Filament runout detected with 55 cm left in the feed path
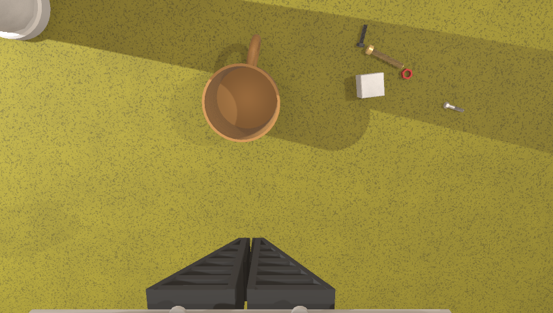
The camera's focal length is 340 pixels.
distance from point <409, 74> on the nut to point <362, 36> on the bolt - 8.3 cm
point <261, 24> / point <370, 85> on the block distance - 16.5 cm
